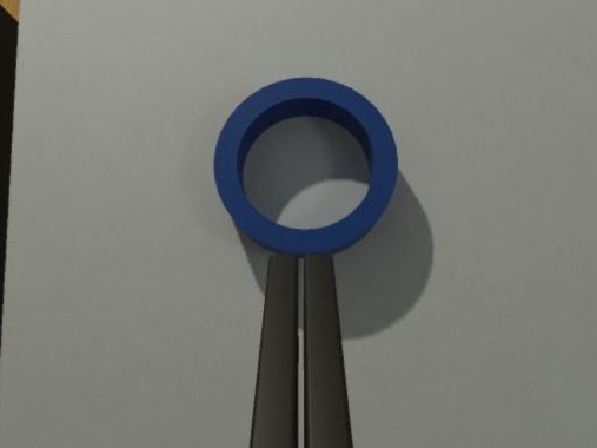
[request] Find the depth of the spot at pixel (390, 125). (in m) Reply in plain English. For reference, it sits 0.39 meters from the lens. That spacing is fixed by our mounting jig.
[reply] 0.39 m from the camera.
